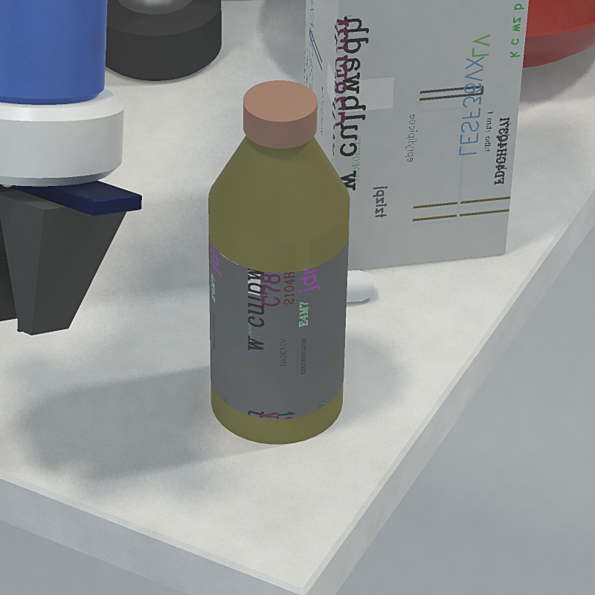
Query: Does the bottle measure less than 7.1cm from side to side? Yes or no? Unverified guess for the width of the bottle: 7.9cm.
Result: yes
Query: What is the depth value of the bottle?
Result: 90.5cm
